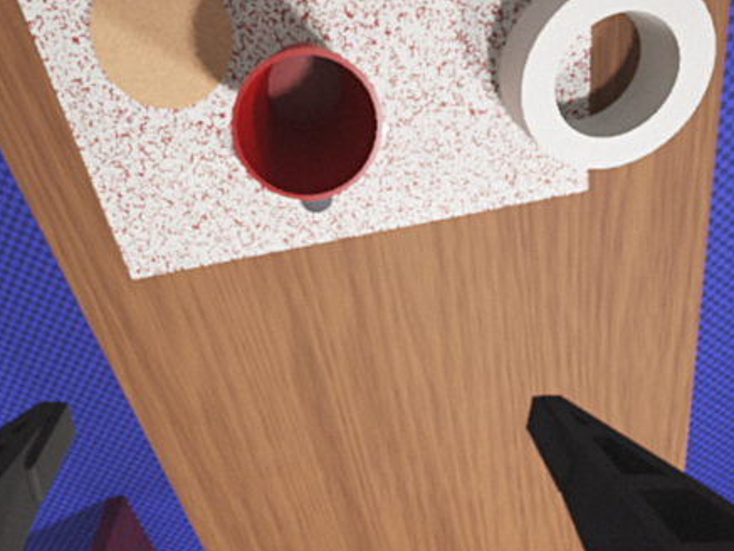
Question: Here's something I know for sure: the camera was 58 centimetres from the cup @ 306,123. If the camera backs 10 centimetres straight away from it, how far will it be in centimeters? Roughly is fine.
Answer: 68

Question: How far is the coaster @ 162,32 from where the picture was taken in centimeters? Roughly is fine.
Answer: 53

